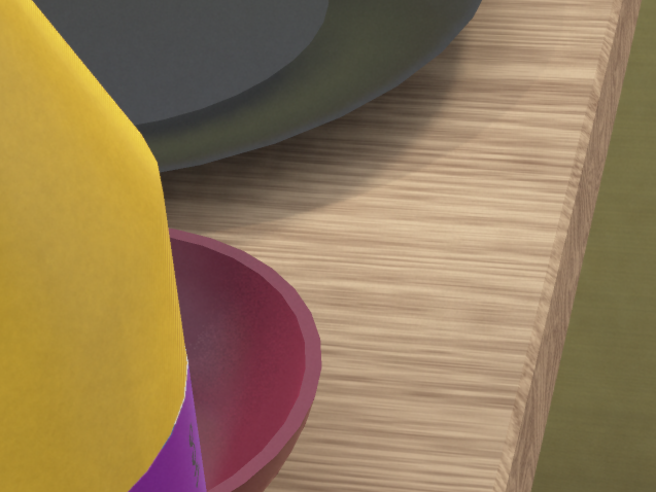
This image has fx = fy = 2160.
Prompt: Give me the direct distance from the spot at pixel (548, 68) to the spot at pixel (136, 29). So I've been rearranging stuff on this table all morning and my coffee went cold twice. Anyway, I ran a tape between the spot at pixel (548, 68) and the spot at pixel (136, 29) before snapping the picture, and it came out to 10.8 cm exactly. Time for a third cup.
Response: 10.8 cm

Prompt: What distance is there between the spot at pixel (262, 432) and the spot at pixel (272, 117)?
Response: 11.3 cm

